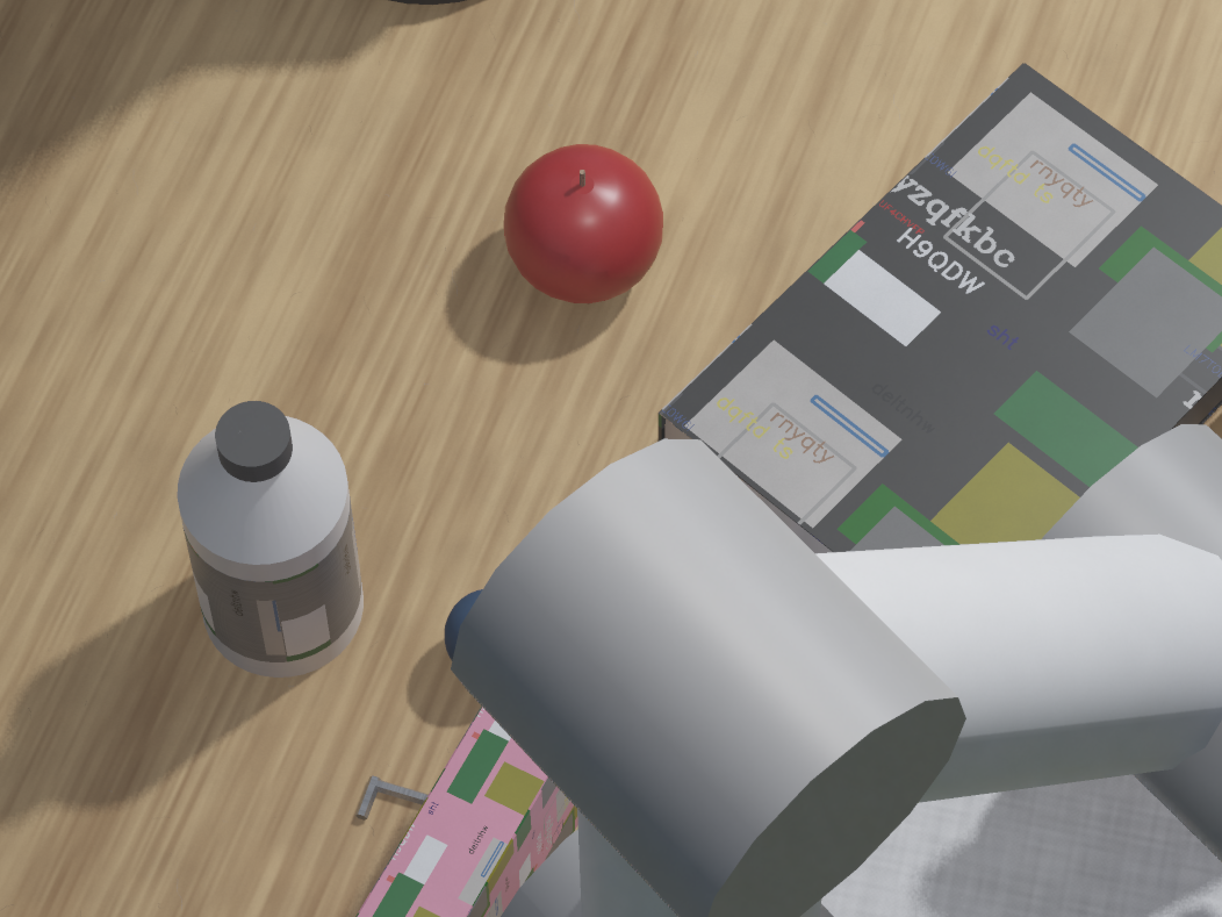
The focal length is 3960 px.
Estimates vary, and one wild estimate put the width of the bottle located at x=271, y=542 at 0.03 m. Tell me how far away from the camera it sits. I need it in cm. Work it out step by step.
Real size ~ 6.8 cm
Endpoints: (189, 555), (352, 522)
Size in the image = sqrt((352 - 189)**2 + (555 - 522)**2) = 166 px
Distance from the camera = focal length * real size / size in the image = 3960 * 6.8 / 166 = 162.2 cm
